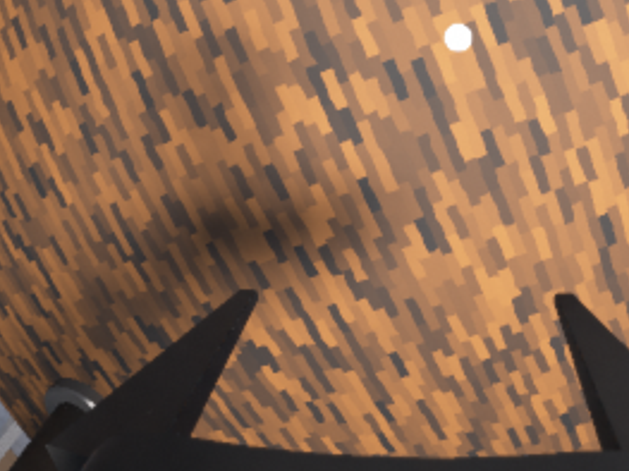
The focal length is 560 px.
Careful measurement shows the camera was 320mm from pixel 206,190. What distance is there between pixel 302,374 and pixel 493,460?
319mm
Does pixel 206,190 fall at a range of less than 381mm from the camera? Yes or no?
yes
